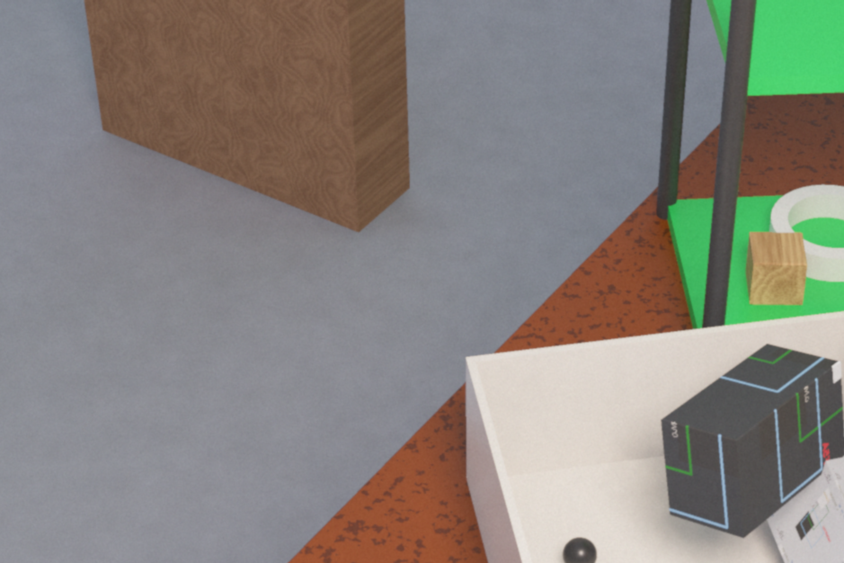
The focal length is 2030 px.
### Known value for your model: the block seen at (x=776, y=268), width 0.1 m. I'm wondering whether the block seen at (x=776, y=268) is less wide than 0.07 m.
No

